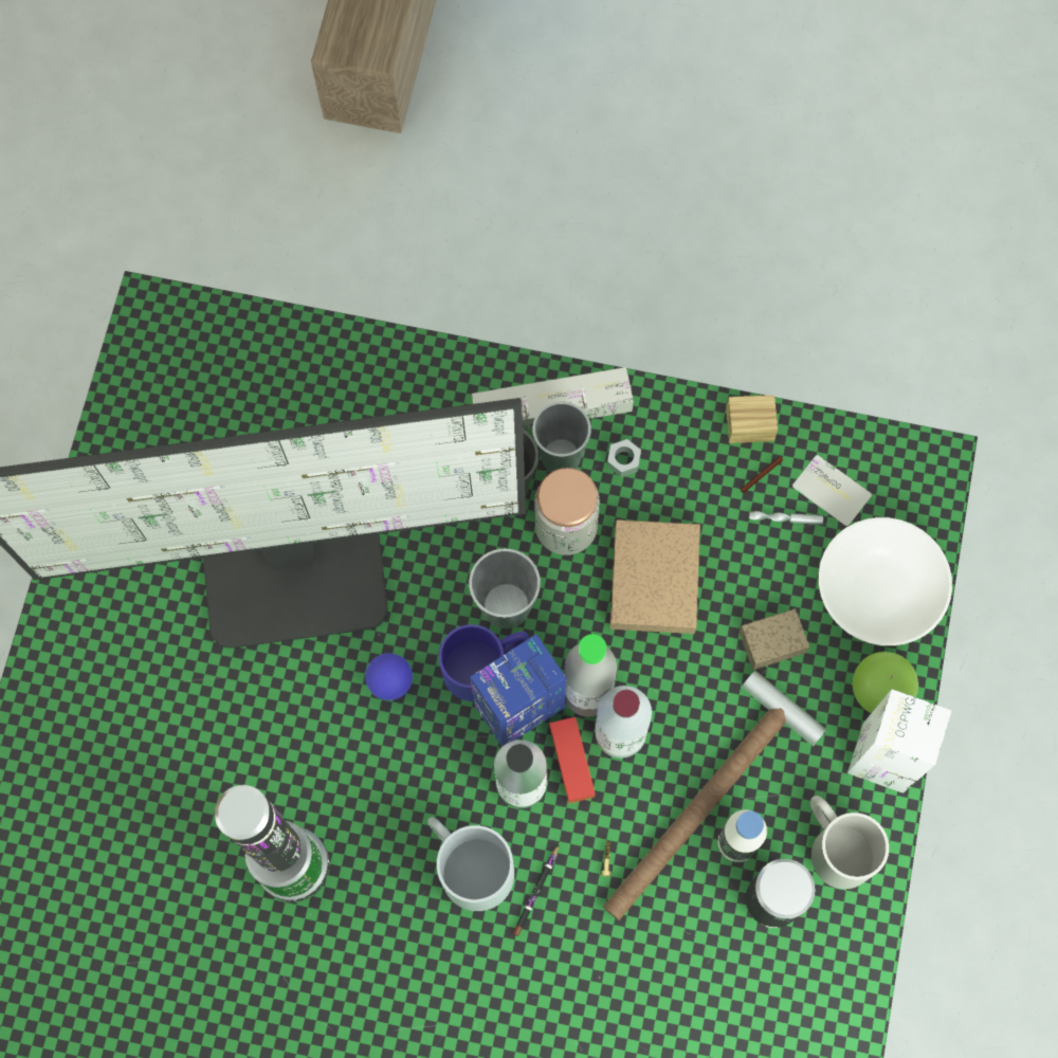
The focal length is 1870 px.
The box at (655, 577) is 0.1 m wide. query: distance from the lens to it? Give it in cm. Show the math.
Real span ≈ 10.0 cm (given)
Edge pixels: (612, 574), (697, 578)
Span in pixels = √((697 - 612)² + (578 - 574)²) = 85 px
Depth = focal length · real span / span in pixels = 1870 · 10.0 / 85 = 220.0 cm
